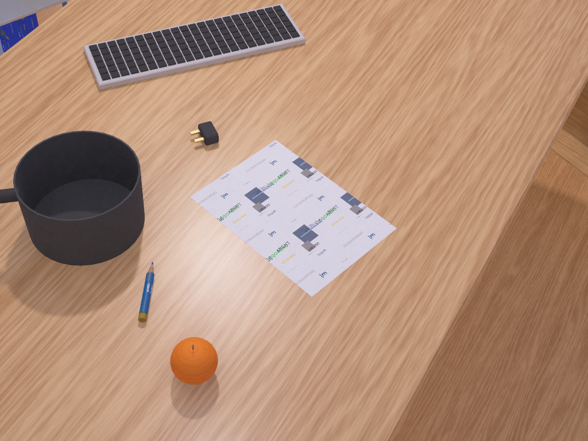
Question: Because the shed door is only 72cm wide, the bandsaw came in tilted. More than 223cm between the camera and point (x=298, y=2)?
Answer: No.

